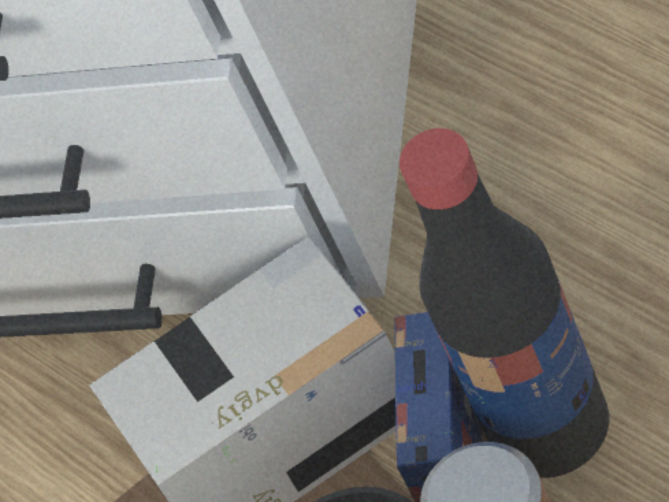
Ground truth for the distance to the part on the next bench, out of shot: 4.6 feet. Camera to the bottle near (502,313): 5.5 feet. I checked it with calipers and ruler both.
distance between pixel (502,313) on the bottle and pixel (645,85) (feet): 1.2
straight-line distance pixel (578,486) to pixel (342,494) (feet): 0.6
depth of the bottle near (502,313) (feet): 5.5
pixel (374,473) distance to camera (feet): 6.1
